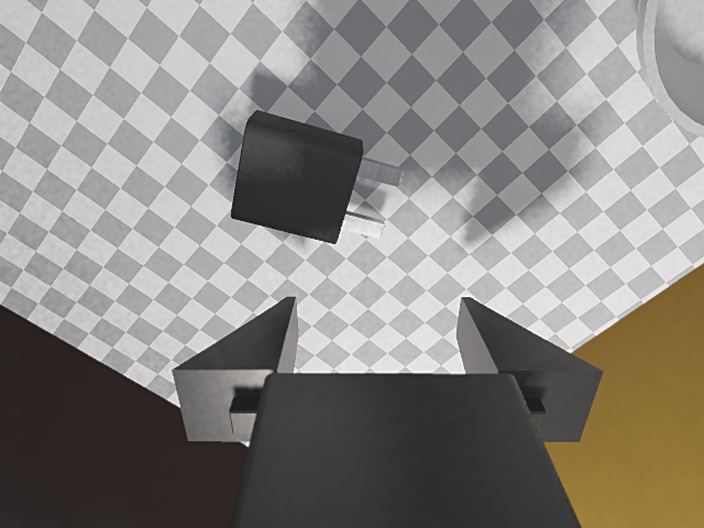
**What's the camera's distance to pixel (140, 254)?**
198 millimeters.

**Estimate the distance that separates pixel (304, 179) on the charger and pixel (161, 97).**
62 millimeters.

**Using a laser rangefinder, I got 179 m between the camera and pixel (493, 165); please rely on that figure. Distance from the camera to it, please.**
That 179 m doesn't fit this picture. I'd estimate 179 millimeters.

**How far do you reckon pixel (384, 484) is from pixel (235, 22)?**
148 millimeters.

